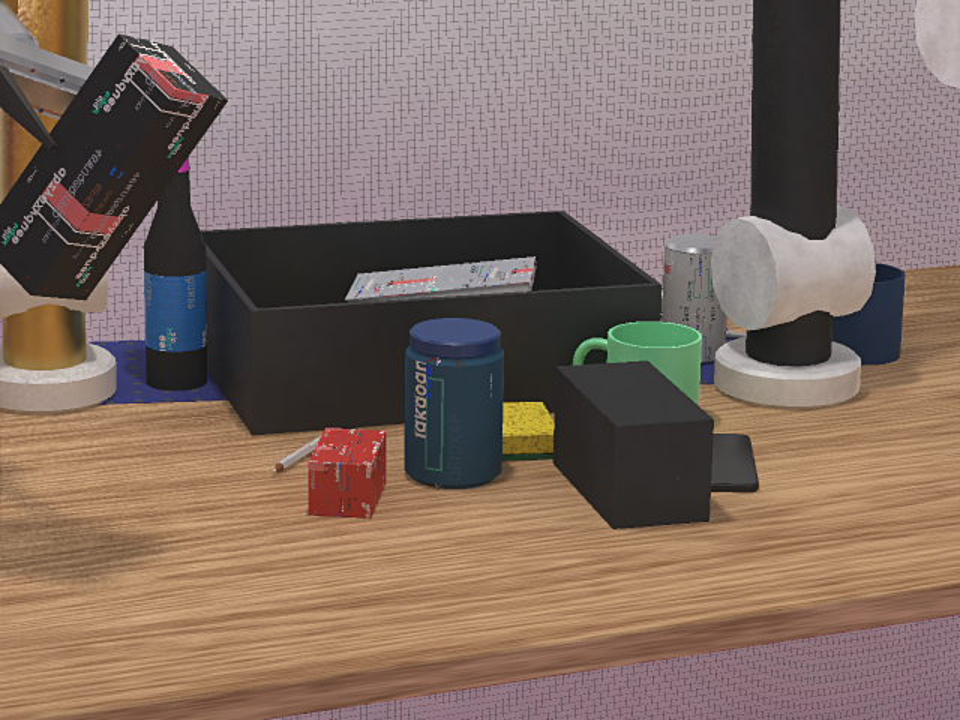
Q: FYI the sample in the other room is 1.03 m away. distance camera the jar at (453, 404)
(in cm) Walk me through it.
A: True size ~ 15.1 cm
Opposite edges: (453, 488), (455, 318)
Size in pixels = sqrt((455 - 453)**2 + (488 - 318)**2) = 170 px
Focal length ~ 2820 px
Distance from the camera = focal length * true size / size in pixels = 2820 * 15.1 / 170 = 250.5 cm
